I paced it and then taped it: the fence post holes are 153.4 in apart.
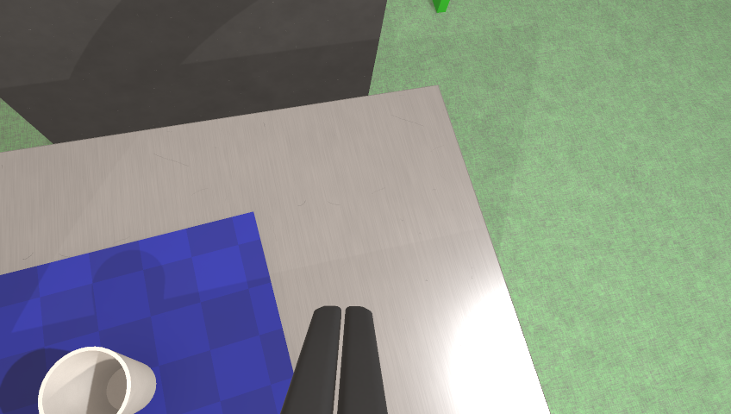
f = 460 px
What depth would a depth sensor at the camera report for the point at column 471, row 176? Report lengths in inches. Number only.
61.6
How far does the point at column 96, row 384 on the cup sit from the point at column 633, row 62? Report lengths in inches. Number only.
80.8
